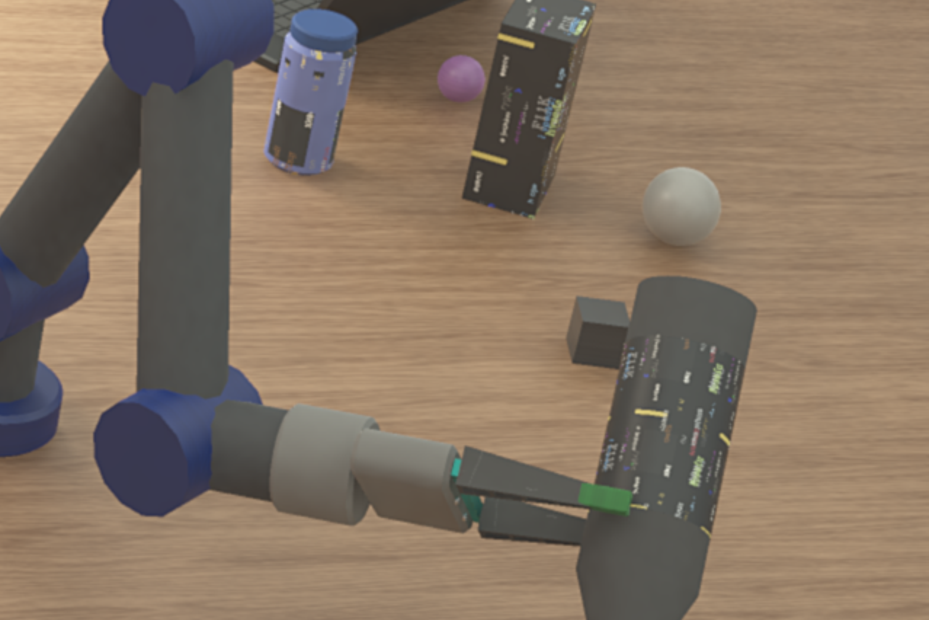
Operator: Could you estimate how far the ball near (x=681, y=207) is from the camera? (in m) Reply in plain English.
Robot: Depth: 2.61 metres.
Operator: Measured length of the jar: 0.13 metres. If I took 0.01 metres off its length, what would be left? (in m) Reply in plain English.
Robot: That would be 0.12 metres.
